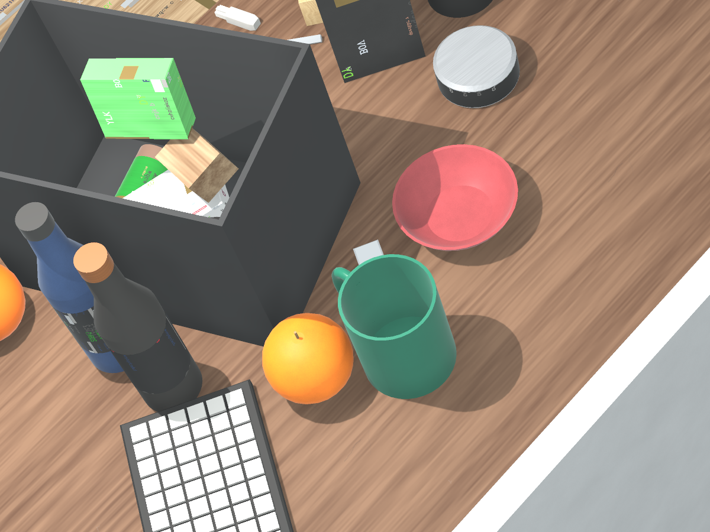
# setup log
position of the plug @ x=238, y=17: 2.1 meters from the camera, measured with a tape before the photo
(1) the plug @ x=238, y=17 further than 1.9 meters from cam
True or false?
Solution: True
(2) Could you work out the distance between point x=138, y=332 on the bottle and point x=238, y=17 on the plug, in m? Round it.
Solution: 0.6
